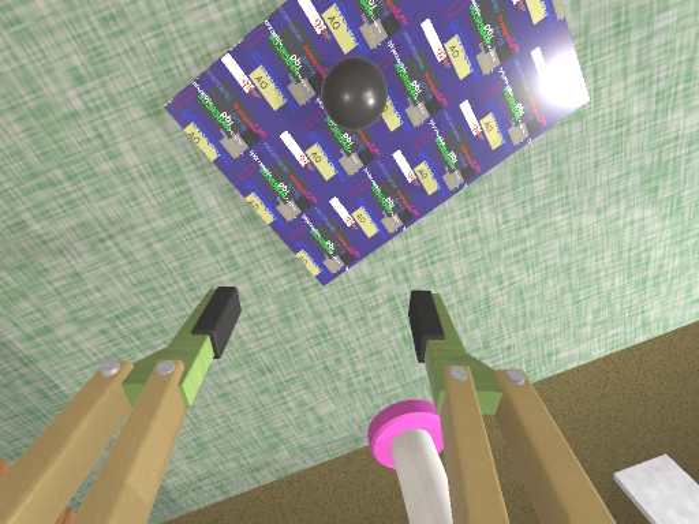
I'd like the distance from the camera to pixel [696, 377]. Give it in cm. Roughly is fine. about 158 cm
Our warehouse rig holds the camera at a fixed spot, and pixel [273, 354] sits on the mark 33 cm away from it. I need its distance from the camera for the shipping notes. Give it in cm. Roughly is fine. 33 cm
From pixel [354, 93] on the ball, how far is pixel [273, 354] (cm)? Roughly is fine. about 24 cm
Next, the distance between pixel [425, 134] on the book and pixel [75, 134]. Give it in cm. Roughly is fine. about 23 cm
